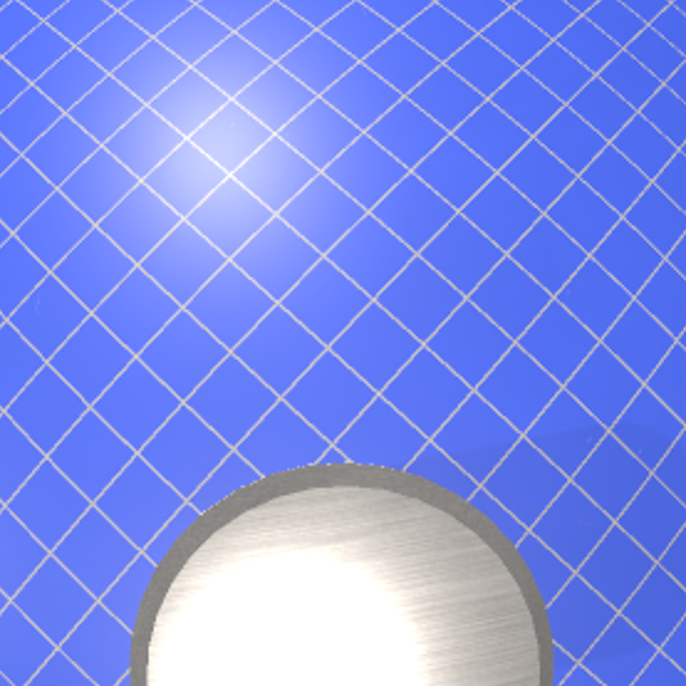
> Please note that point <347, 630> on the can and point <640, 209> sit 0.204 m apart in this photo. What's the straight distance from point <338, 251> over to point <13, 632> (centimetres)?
16.8 centimeters
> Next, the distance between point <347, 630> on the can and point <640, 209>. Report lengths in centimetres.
I get 20.4 centimeters.
